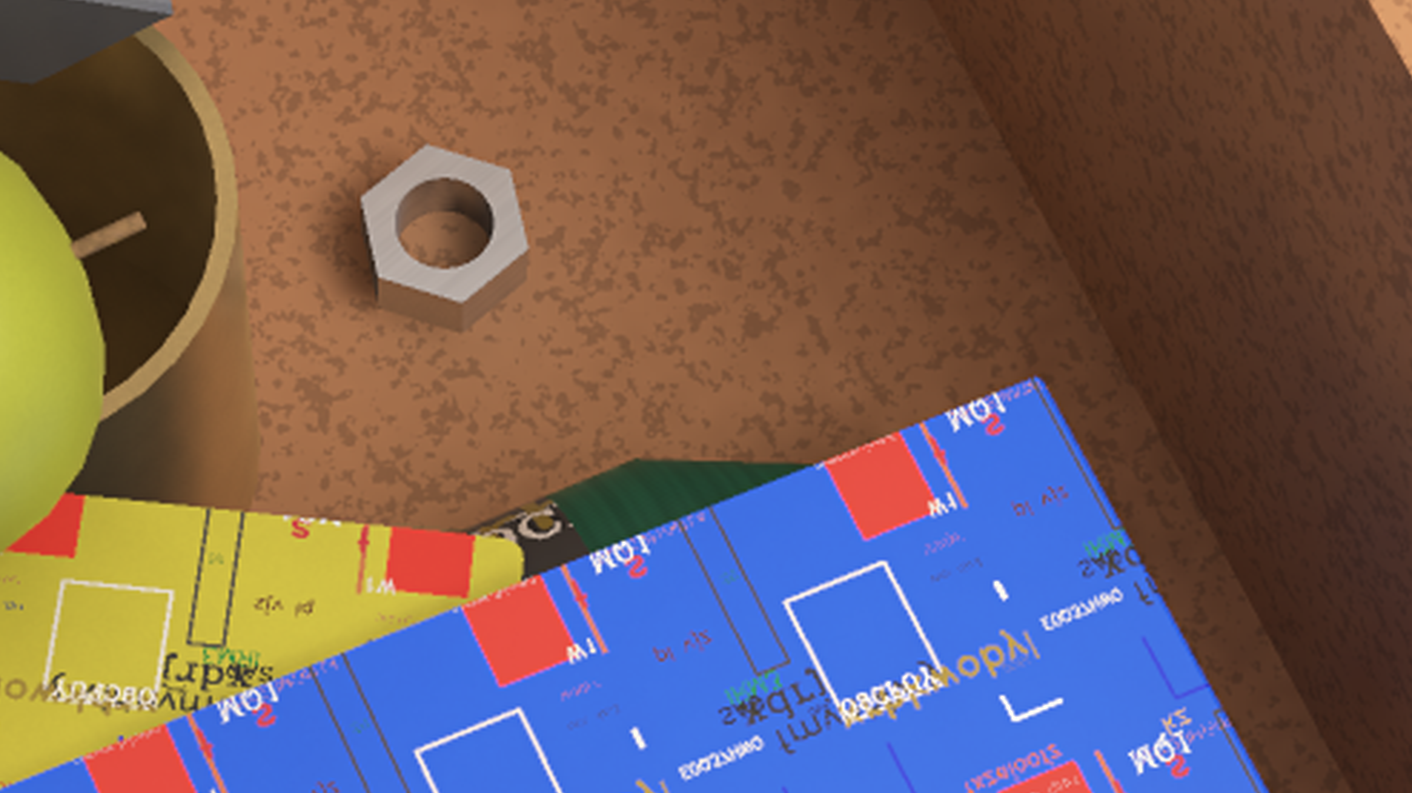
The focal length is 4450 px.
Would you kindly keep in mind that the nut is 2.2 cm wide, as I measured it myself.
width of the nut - 2.2 cm
